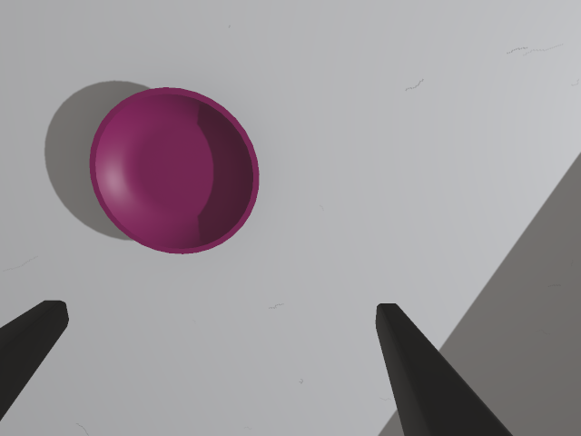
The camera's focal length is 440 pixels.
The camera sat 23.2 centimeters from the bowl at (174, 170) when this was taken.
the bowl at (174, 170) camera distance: 23.2 centimeters.
